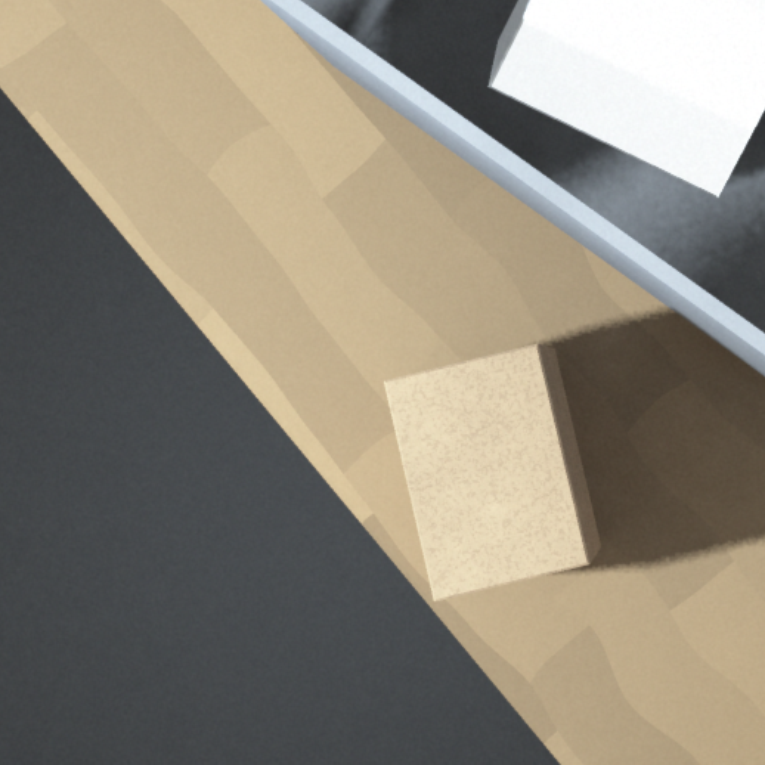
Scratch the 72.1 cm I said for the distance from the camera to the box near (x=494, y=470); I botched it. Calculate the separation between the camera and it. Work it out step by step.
Actual span: about 5.8 cm
Edges: (409, 490), (577, 451)
Span in the image = sqrt((577 - 409)^2 + (490 - 451)^2) = 172 px
Focal length: about 2440 px
Depth = focal length * actual span / span in the image = 2440 * 5.8 / 172 = 82.3 cm
